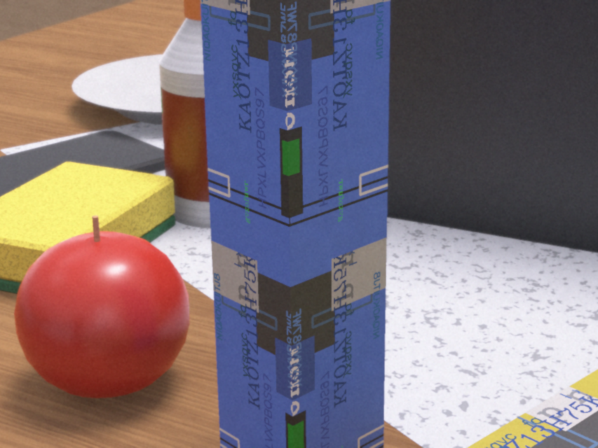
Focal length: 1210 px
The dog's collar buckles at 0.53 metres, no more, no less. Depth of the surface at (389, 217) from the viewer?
The camera is 0.654 metres from the surface at (389, 217).
